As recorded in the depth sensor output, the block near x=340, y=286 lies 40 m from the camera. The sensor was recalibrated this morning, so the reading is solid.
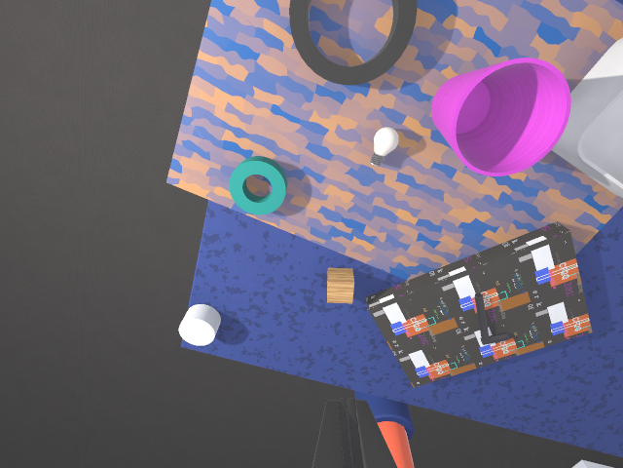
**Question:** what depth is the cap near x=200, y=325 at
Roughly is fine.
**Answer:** 43 centimeters.

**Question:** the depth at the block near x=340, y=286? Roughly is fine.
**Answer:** It looks closer to 40 centimeters, so I'd double-check that 40 m.

